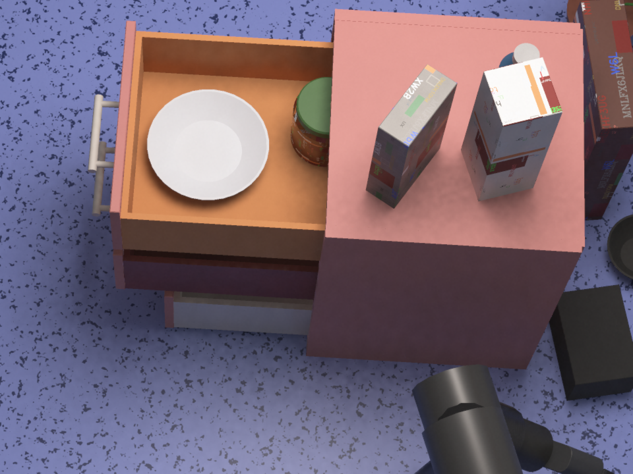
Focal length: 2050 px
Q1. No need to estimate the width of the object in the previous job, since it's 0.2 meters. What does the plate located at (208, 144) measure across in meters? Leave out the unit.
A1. 0.15

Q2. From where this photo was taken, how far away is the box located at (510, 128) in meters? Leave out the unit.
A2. 2.26

